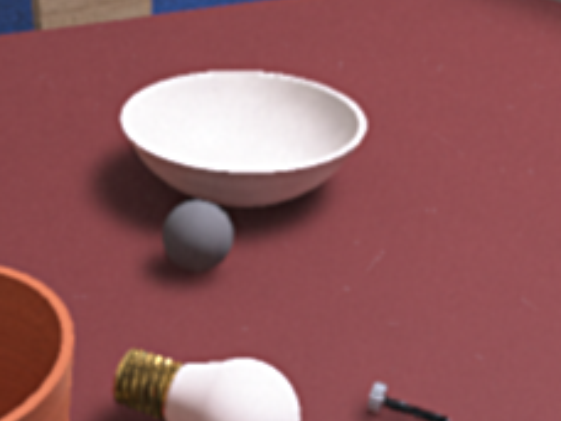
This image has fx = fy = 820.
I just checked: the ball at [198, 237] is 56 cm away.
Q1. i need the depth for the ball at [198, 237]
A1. 56 cm

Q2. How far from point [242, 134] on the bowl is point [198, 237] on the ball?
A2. 23 cm

